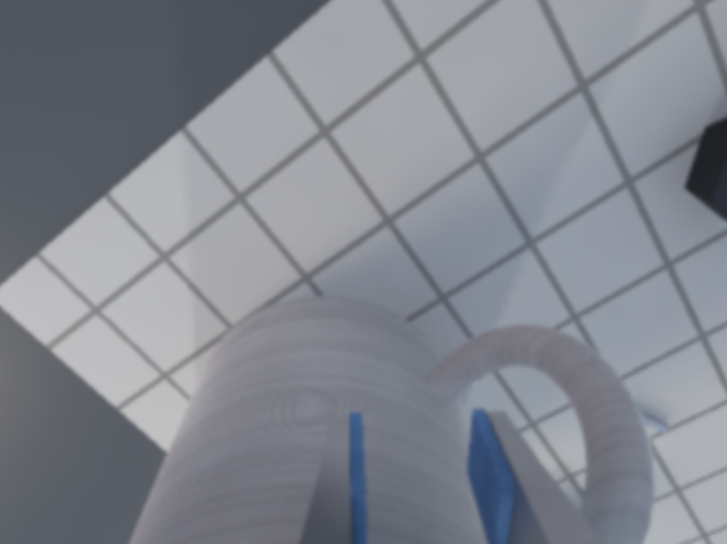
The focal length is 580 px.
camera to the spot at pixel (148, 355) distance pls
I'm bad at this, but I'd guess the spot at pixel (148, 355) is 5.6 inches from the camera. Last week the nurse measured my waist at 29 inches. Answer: 6.8 inches.
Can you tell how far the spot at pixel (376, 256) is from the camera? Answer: 6.4 inches.
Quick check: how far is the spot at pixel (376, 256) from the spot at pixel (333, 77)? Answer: 1.8 inches.
